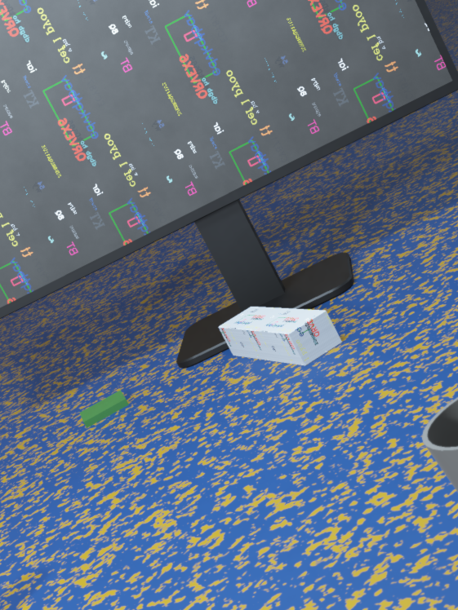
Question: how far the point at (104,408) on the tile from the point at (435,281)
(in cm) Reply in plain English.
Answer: Close to 40 centimeters.

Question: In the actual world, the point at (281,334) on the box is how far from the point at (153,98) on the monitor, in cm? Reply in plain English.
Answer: Close to 36 centimeters.

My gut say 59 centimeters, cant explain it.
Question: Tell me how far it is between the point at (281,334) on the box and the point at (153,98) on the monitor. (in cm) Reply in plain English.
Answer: I get 36 centimeters.

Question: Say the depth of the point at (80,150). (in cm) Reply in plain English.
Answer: The depth is 158 centimeters.

